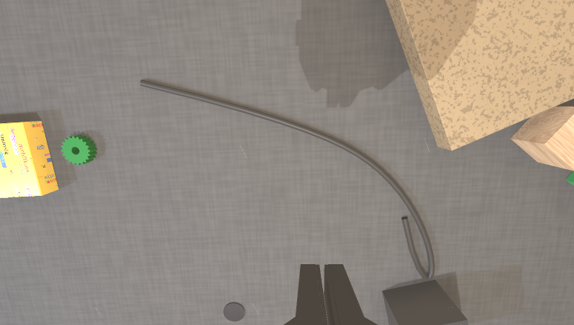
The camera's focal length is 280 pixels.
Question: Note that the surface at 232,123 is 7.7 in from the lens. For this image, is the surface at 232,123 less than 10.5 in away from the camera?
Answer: yes

